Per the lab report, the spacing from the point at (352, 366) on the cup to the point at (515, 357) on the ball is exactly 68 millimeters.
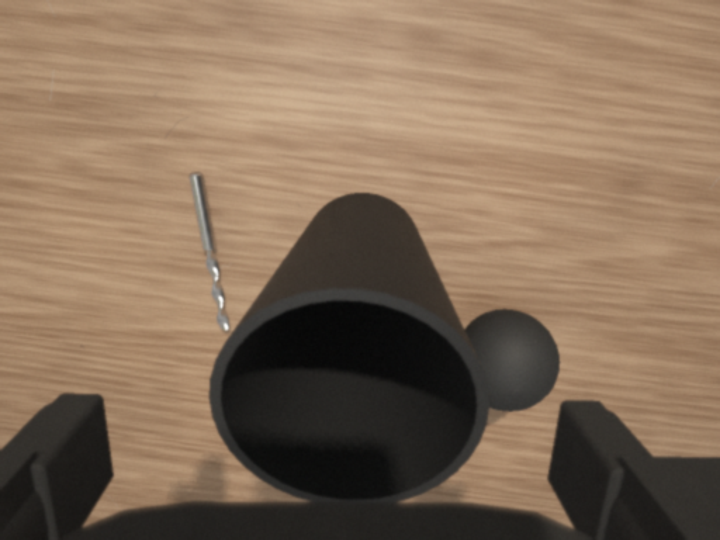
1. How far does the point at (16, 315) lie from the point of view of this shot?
approximately 263 millimeters
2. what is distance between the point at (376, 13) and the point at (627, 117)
approximately 109 millimeters
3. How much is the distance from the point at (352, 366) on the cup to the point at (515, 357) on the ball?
68 millimeters
